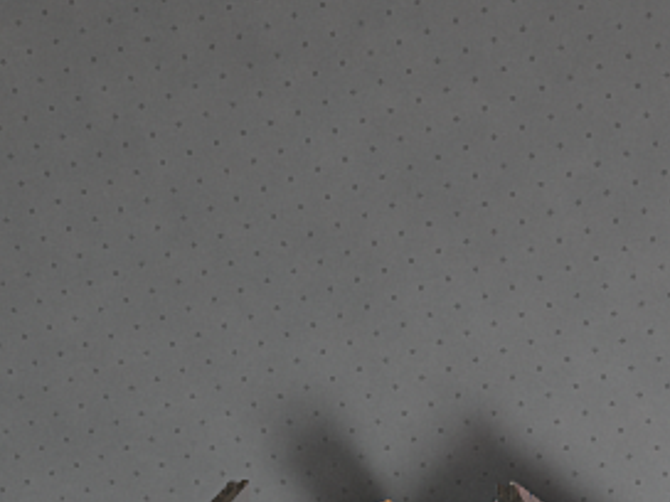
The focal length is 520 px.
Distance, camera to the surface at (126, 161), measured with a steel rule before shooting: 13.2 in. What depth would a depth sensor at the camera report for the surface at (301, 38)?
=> around 12.5 in
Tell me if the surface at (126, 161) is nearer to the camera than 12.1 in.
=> no
